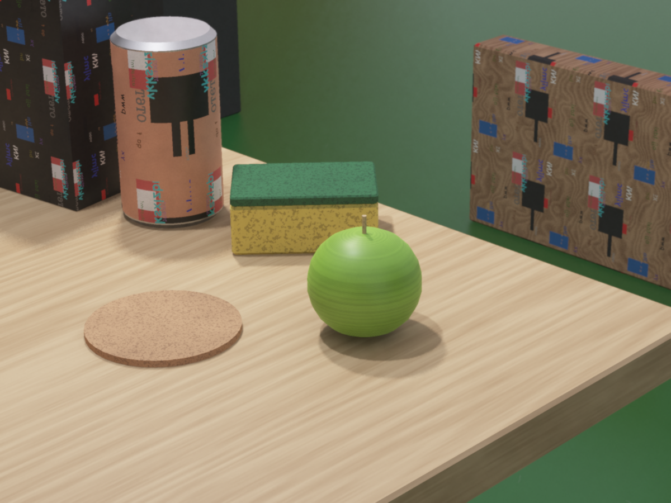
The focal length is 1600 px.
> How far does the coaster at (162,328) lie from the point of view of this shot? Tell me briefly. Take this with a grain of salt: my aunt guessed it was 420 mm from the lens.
Looks like 877 mm.
